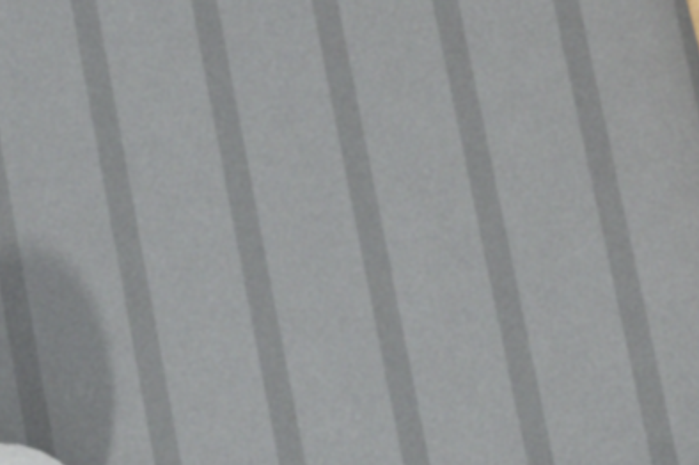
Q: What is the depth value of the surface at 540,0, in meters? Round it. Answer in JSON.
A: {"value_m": 0.45}
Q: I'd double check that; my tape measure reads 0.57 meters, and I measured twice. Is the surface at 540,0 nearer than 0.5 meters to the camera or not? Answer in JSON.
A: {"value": false}
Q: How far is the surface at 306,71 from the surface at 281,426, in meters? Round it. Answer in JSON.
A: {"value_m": 0.09}
